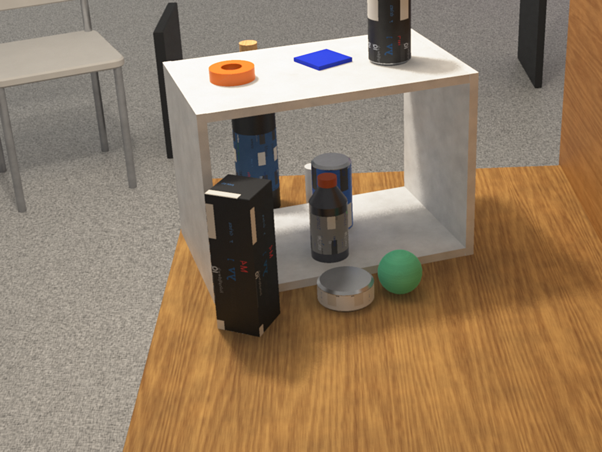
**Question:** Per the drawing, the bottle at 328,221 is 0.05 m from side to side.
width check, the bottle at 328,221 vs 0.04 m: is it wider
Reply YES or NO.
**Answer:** YES

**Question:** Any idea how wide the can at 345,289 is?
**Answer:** 0.07 m wide.

